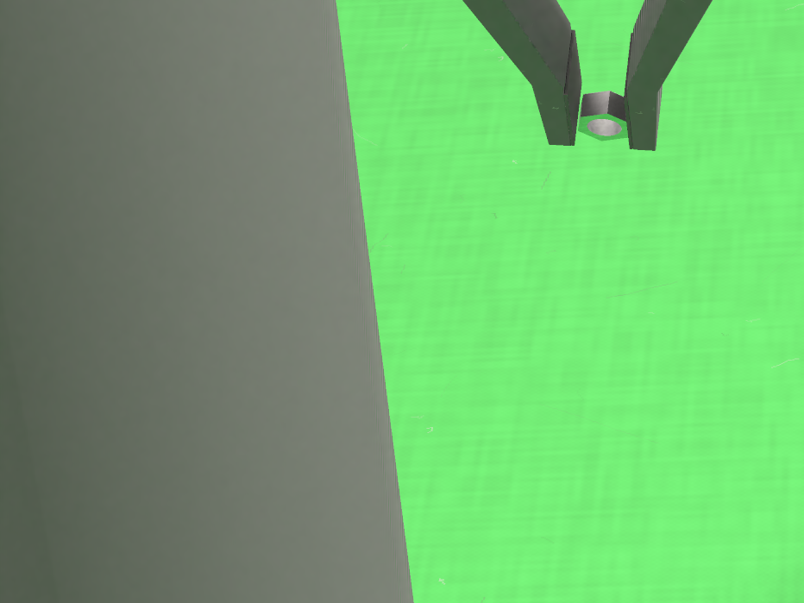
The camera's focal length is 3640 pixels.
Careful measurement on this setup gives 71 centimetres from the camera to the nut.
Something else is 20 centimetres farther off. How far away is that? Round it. 91 centimetres
